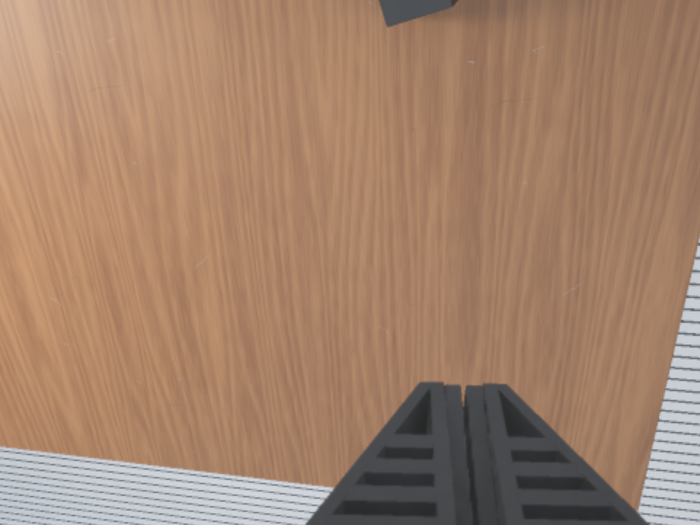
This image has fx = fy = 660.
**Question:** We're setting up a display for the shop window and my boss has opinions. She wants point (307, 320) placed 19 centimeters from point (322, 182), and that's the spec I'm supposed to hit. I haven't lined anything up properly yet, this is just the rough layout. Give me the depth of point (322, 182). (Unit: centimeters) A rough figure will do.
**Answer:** 42

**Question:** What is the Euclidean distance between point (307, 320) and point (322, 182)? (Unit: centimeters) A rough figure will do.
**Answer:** 11

